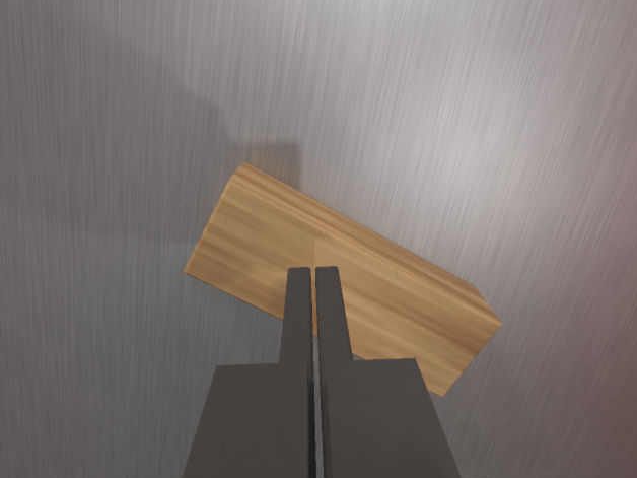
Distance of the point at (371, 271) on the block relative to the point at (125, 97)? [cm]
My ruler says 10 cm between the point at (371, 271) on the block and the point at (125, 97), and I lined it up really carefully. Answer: 10 cm
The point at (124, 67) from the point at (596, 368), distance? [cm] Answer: 21.6 cm
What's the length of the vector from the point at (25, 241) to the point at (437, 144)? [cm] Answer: 15.5 cm
